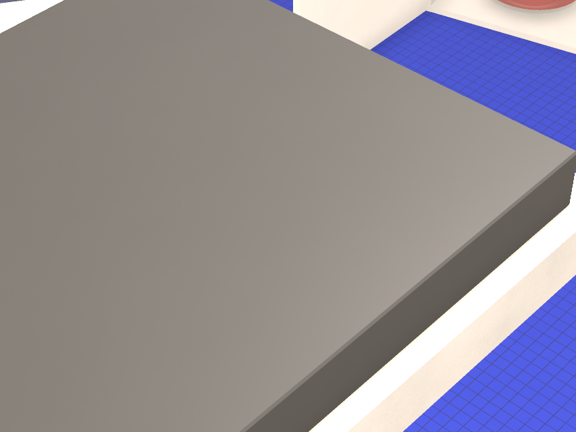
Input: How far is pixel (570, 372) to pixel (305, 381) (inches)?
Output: About 51.3 in, straight-line.
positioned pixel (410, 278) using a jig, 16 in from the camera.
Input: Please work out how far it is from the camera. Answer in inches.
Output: That's 16 in.
